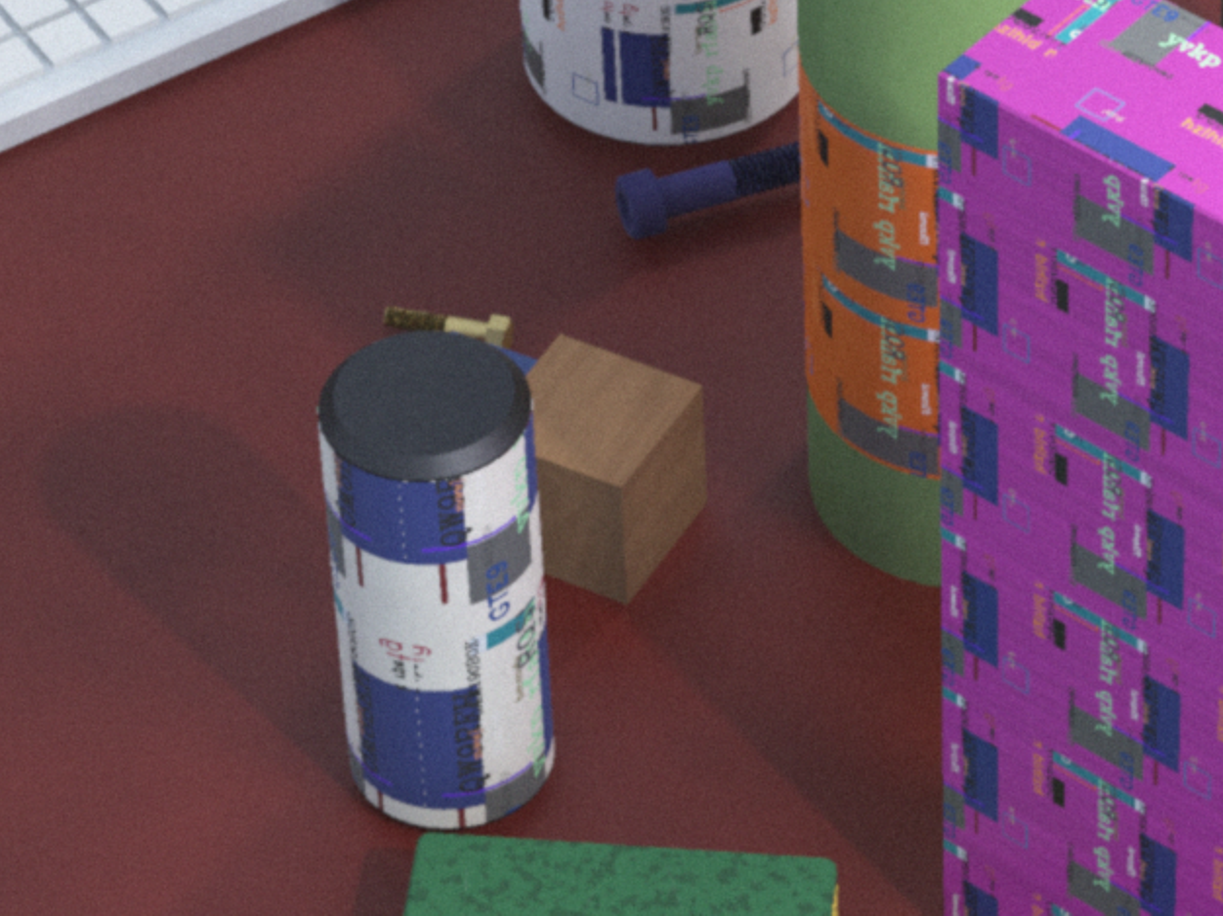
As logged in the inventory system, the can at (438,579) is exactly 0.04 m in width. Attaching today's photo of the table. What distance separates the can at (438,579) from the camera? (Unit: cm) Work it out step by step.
Physical size ≈ 4.0 cm (as stated)
Edges: (335, 587), (542, 573)
Size in the image = √((542 − 335)² + (587 − 573)²) = 207 px
Focal length ≈ 6890 px
Distance from the camera = focal length × physical size ÷ size in the image = 6890 × 4.0 ÷ 207 = 133.1 cm
